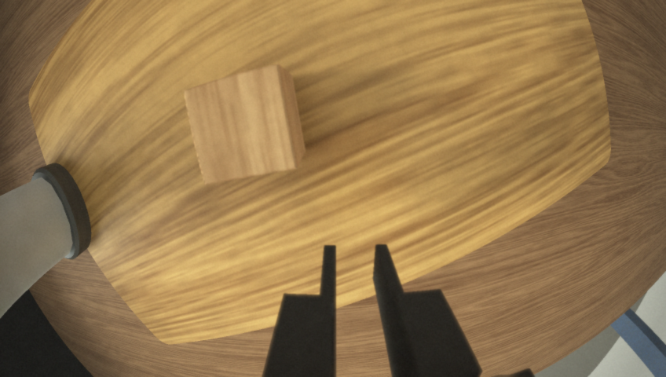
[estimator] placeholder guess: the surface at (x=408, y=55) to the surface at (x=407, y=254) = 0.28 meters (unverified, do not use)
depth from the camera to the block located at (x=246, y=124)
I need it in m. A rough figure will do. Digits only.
0.09

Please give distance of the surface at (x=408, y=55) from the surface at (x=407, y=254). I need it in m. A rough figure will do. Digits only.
0.12

